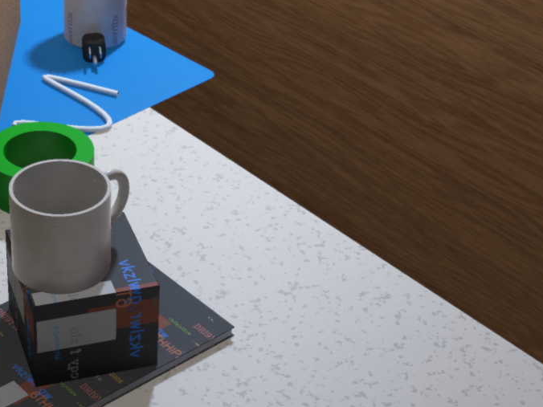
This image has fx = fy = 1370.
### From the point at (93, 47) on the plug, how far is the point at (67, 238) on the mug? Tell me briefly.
Somewhere around 23.2 inches.

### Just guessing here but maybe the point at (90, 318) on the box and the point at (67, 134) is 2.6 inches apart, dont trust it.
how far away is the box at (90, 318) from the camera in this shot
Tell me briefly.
45.2 inches or so.

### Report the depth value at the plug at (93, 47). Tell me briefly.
Roughly 65 inches.

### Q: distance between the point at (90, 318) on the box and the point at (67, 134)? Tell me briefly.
Just about 13.4 inches.

